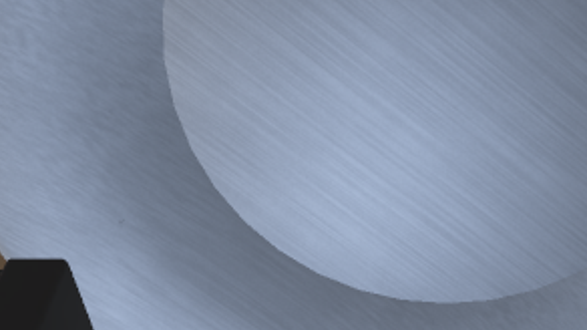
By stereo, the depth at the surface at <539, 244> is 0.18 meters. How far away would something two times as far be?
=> 0.36 meters
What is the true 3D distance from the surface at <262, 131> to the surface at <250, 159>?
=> 0.007 meters
